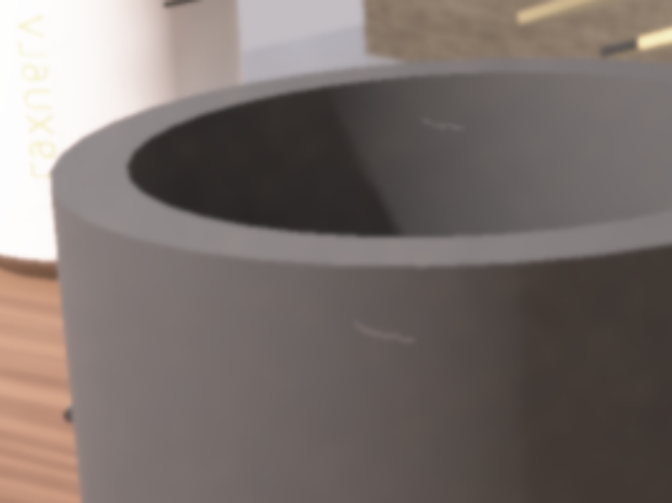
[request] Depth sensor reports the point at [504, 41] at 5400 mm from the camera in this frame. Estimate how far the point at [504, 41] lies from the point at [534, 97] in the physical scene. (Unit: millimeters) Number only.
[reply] 5184
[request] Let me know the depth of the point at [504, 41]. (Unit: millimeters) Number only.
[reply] 5400
